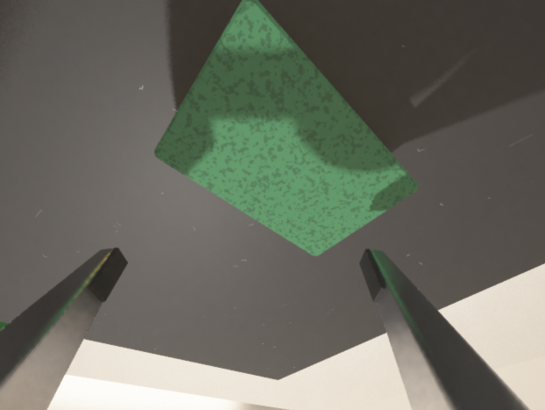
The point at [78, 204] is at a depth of 0.141 m.
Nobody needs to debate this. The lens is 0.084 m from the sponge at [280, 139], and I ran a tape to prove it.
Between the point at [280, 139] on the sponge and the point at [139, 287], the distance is 0.199 m.
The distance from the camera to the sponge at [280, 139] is 0.084 m.
